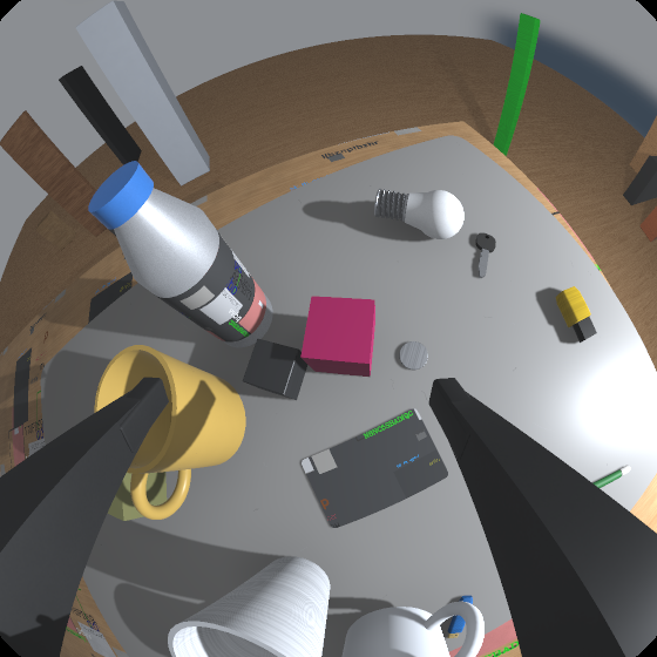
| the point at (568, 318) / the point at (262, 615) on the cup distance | 0.276 meters |
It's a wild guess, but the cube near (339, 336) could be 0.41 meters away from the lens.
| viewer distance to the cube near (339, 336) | 0.161 meters |
